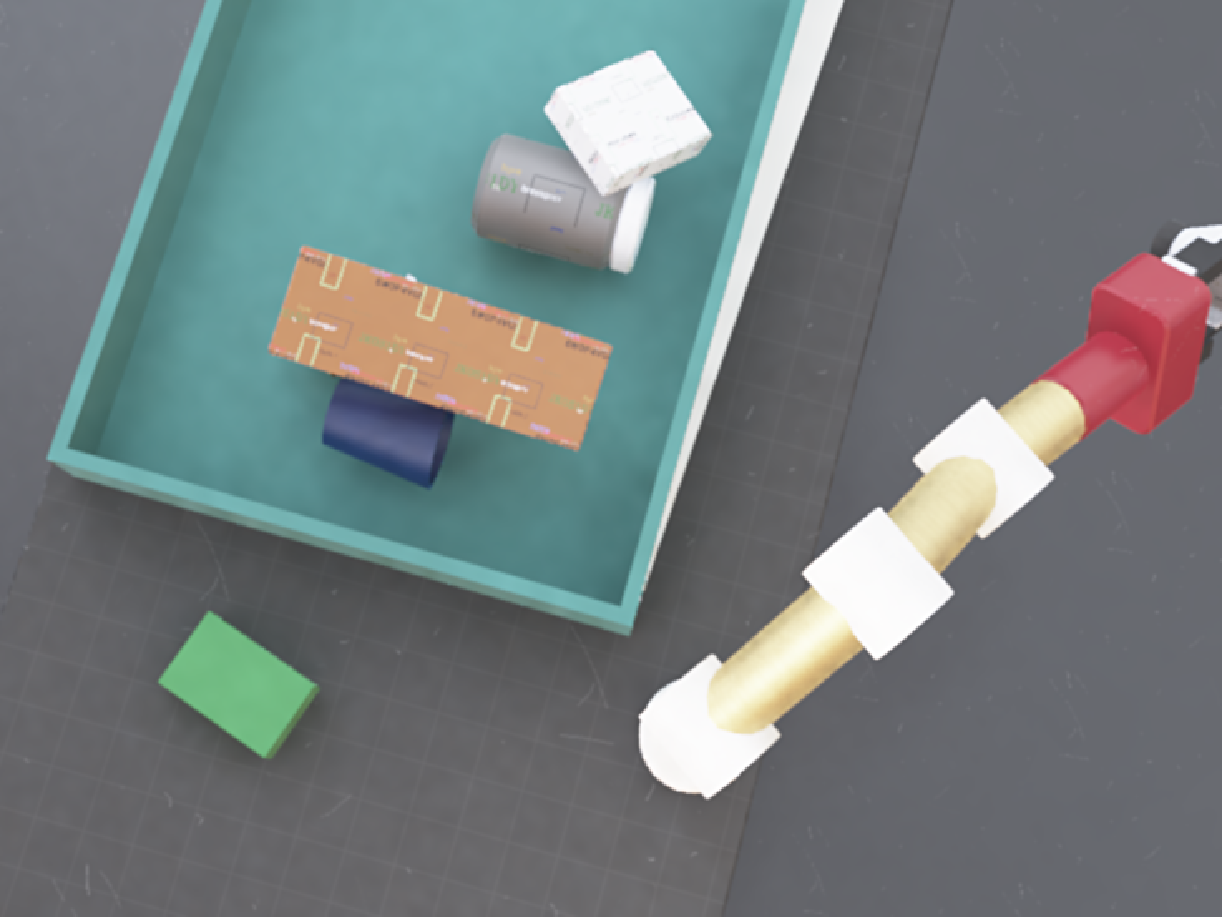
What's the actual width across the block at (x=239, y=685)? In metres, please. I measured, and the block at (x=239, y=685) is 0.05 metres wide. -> 0.05 metres
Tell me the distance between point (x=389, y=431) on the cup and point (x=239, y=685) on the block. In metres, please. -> Approximately 0.17 metres
